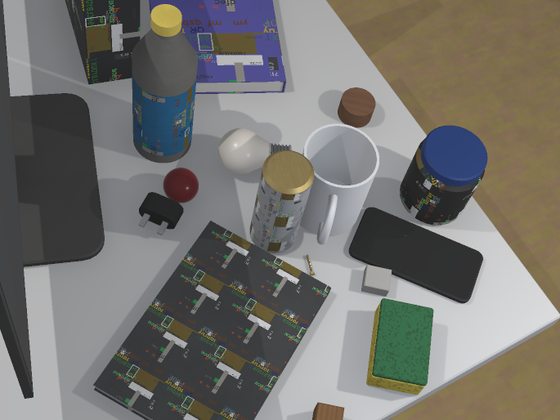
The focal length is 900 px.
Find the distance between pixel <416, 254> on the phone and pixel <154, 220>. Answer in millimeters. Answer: Around 299 mm.
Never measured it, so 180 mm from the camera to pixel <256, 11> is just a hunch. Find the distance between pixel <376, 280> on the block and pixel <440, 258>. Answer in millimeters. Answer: 88 mm
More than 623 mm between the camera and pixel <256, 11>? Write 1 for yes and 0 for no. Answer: 1
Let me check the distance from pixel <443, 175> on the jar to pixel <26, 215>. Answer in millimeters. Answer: I'd say 453 mm.
